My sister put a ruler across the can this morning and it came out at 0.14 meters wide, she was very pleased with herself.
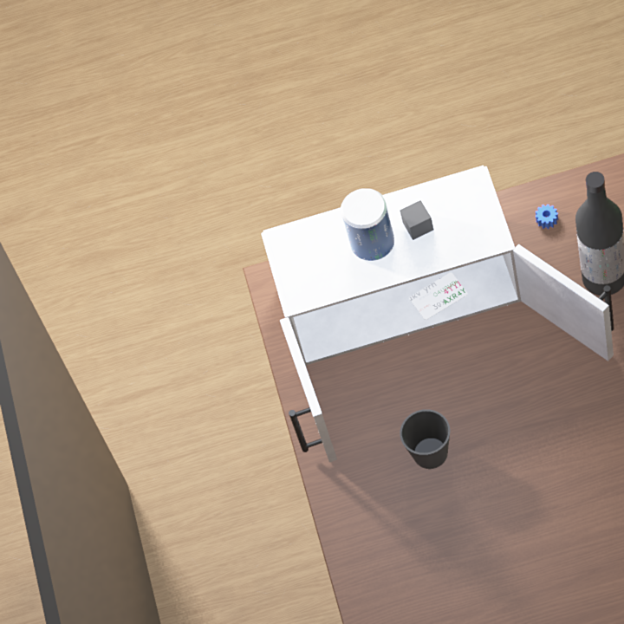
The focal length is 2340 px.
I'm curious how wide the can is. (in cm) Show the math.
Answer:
Actual span = 14.0 cm, as given
Answer: 14.0 cm
